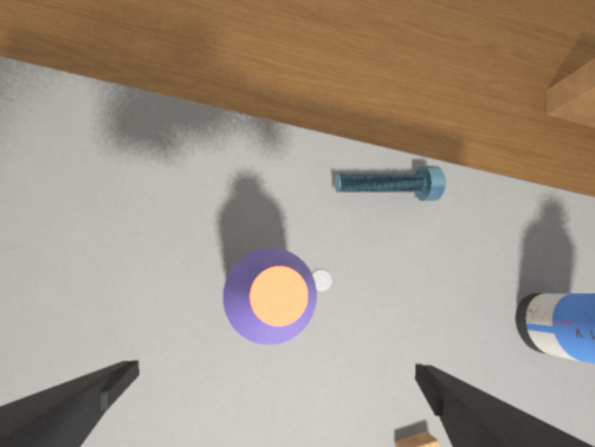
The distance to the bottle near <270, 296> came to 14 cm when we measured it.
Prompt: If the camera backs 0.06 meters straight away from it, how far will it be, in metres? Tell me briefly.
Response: That would be 0.2 meters.

